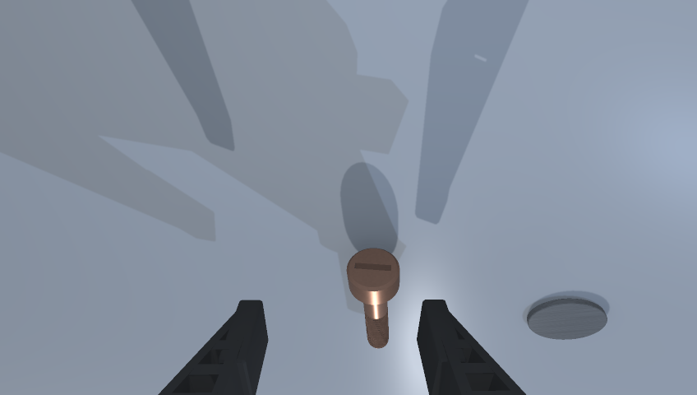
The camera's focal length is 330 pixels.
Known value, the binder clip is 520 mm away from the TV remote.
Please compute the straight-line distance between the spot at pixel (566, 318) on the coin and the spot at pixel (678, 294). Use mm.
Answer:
Roughly 29 mm.
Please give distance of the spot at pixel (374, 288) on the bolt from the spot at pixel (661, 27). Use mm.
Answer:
Roughly 77 mm.
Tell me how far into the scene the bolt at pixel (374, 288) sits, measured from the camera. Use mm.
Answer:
Roughly 90 mm.
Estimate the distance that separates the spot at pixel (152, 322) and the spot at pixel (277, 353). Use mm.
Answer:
Roughly 63 mm.
